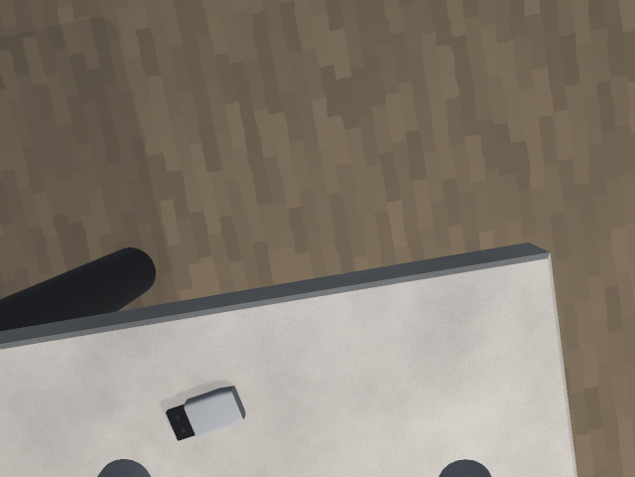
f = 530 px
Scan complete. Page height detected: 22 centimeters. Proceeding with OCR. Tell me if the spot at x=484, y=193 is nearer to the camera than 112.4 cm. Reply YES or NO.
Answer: YES
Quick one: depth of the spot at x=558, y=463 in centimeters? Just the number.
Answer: 23
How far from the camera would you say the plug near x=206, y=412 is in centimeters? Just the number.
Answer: 22.6
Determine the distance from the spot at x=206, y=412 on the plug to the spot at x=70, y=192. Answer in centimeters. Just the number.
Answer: 84.1
